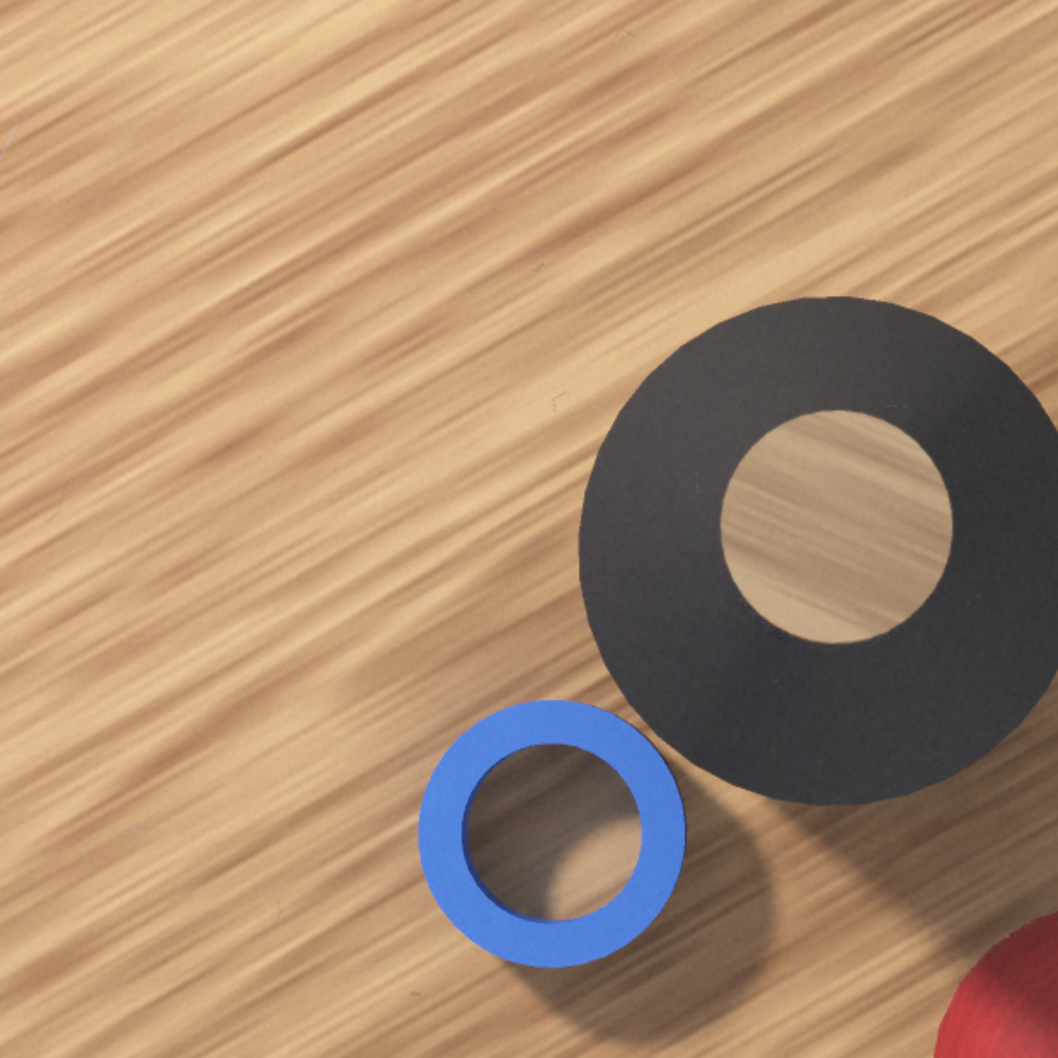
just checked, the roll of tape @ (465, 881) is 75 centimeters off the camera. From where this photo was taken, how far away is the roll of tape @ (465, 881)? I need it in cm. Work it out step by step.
Distance ≈ 75.0 cm, as given
There's nothing to calculate: the depth is 75.0 cm.
